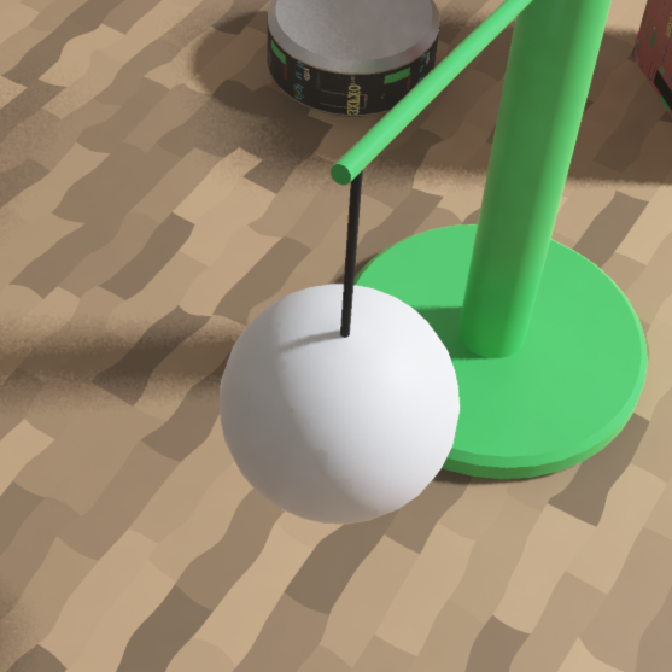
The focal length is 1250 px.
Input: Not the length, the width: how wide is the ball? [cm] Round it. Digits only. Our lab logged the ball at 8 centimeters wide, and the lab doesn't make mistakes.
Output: 8
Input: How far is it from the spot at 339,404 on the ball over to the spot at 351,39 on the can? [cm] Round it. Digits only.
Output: 40
